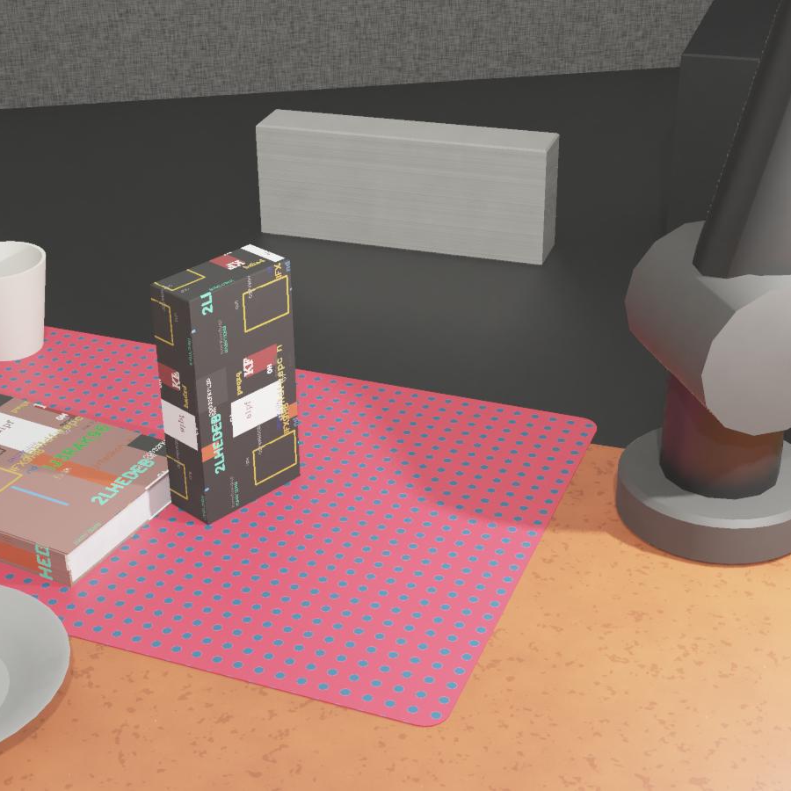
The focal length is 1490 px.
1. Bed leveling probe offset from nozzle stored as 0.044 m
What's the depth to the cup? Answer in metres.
approx. 1.212 m
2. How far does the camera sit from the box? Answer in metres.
approx. 0.984 m
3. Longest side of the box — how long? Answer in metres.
approx. 0.176 m
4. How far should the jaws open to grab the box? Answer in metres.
approx. 0.095 m
